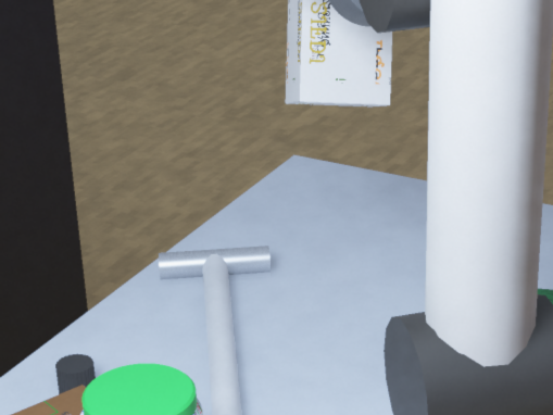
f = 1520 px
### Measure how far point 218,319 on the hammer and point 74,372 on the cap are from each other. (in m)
around 0.15 m

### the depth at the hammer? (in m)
around 1.4 m

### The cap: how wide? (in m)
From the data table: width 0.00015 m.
That 0.00015 m doesn't fit this picture. I'd estimate 0.03 m.

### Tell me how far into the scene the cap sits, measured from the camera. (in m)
around 1.31 m

